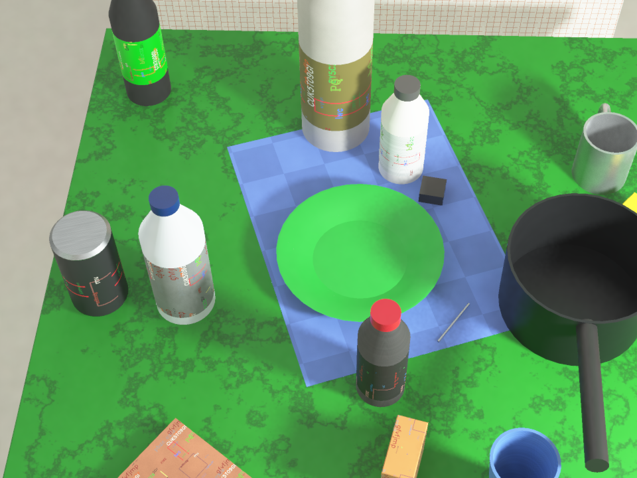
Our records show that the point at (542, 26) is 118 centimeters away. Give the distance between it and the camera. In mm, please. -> 1180 mm
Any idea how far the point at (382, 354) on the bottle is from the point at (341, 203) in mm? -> roughly 203 mm
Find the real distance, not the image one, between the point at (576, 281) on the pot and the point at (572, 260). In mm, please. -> roughly 21 mm
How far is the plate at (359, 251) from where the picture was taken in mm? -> roughly 882 mm
